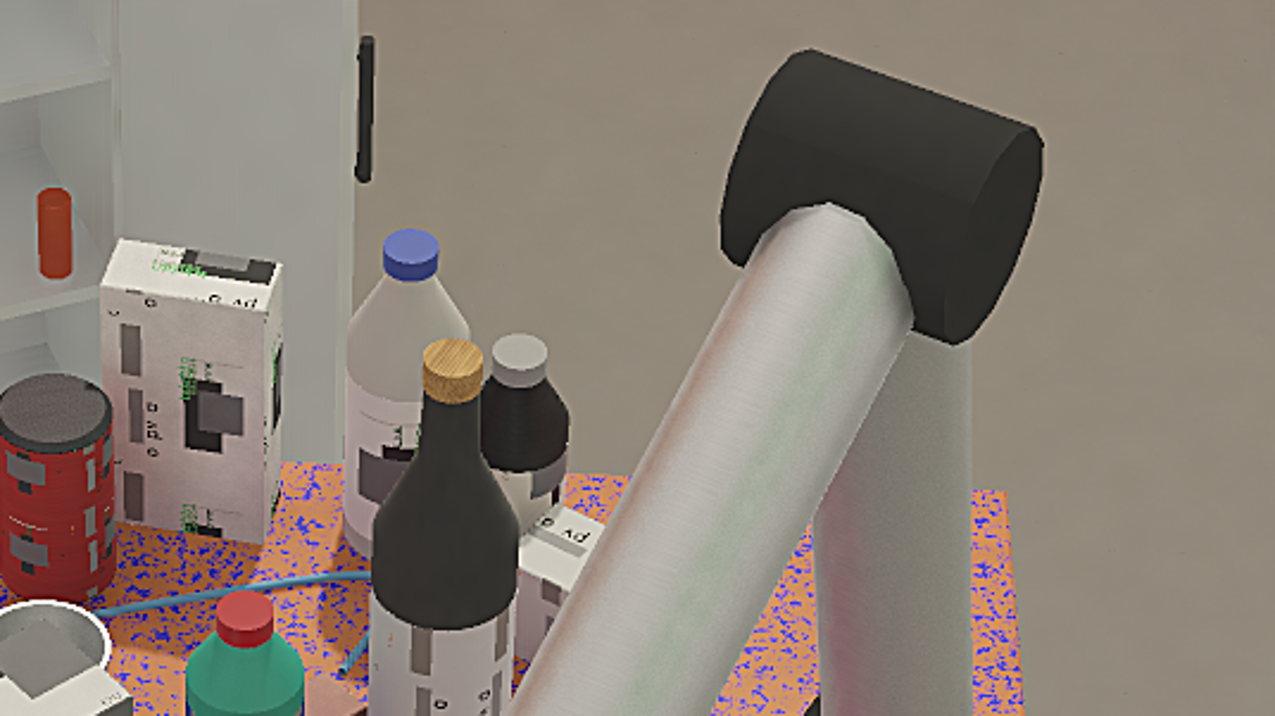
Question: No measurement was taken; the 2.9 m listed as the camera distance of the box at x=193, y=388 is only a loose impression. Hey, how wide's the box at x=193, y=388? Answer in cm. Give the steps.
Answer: Depth ≈ 267.8 cm
Edges: (104, 390), (280, 392)
Size in the image = √((280 − 104)² + (392 − 390)²) = 176 px
Focal length ≈ 4820 px
Real size = depth × size in the image / focal length = 267.8 × 176 / 4820 = 9.8 cm
